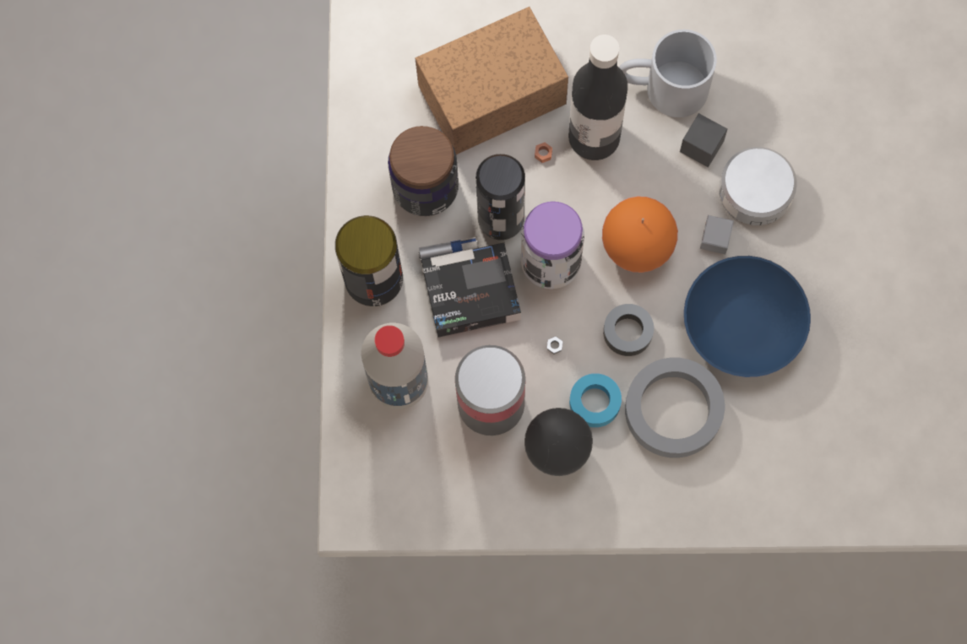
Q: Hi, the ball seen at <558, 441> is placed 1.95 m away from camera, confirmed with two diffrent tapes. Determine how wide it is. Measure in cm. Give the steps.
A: Distance from the camera = 195.0 cm (your figure)
Edges: (524, 441), (592, 441)
Apparent size = 592 − 524 = 68 px
Focal length ≈ 1770 px
Actual size = distance from the camera × apparent size / focal length = 195.0 × 68 / 1770 = 7.5 cm
